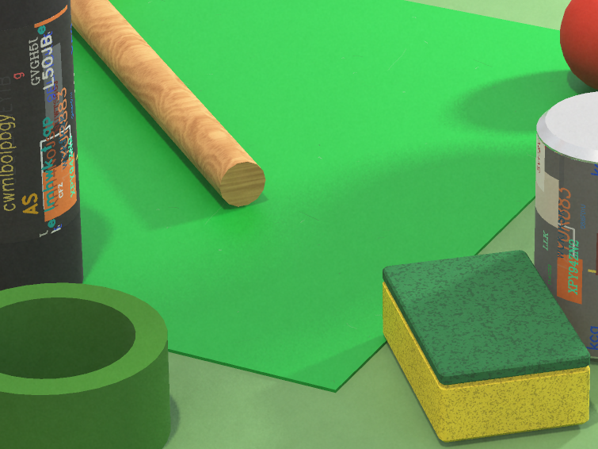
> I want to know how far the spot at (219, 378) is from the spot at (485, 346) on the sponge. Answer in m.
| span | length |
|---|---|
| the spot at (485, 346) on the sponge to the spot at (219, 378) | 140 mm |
0.14
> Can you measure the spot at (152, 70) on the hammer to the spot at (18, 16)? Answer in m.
0.27
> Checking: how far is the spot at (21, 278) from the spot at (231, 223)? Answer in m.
0.14
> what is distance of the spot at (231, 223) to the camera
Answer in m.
1.89
